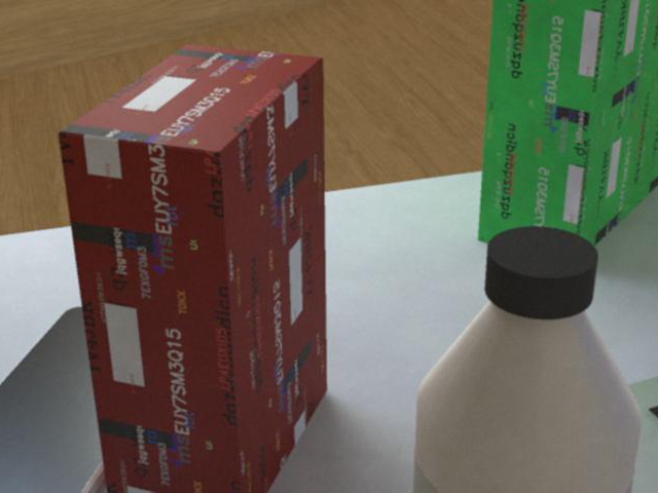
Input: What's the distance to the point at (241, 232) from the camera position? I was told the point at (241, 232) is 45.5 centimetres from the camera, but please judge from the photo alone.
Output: 39.4 centimetres or so.
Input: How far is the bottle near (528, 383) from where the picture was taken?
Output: 29.8 centimetres from the camera.
